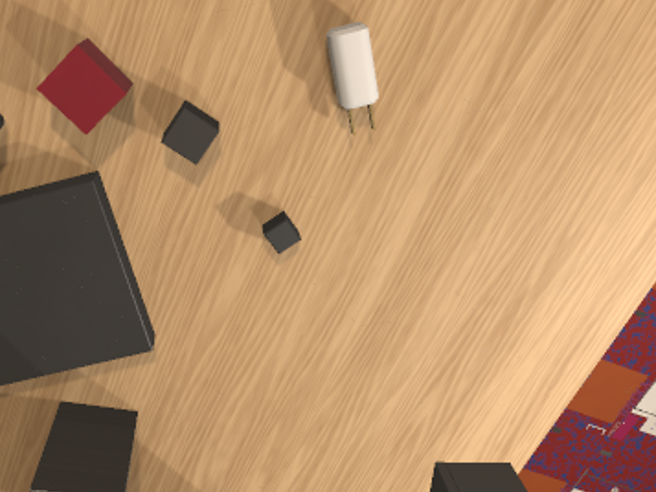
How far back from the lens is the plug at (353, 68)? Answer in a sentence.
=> Along the camera's viewing axis, the plug at (353, 68) is 0.394 metres out.
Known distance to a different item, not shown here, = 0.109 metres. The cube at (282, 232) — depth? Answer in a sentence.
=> The distance between the lens and the cube at (282, 232) is 0.433 metres.
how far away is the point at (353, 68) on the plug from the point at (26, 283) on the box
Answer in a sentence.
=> The straight-line distance between the point at (26, 283) on the box and the point at (353, 68) on the plug is 0.251 metres.
